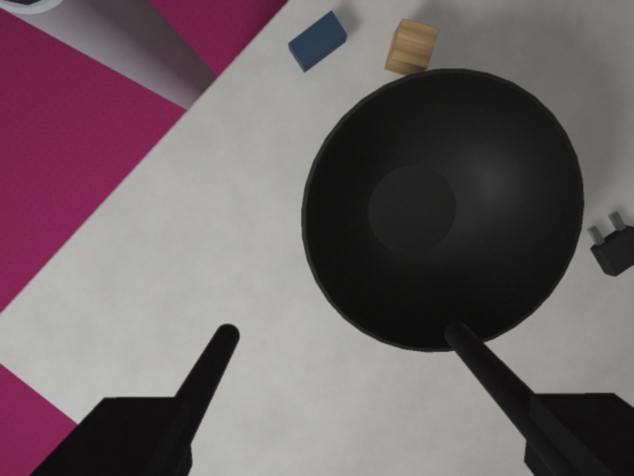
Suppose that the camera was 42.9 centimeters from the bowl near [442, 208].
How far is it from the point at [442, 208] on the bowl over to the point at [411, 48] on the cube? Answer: 18.7 centimeters.
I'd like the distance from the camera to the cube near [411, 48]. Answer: 36.3 centimeters.
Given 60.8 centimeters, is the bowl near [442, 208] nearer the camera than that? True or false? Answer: True.
